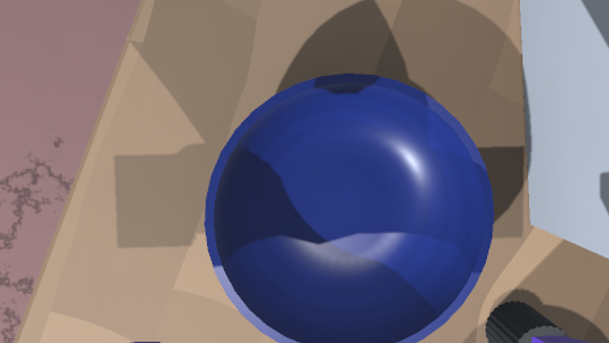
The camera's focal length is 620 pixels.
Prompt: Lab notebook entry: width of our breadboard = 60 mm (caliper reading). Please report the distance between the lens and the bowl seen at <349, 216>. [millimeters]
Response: 231

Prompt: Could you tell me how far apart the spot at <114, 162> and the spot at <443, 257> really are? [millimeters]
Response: 124

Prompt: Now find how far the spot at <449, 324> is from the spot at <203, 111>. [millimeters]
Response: 123

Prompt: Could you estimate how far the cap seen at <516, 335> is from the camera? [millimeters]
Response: 218

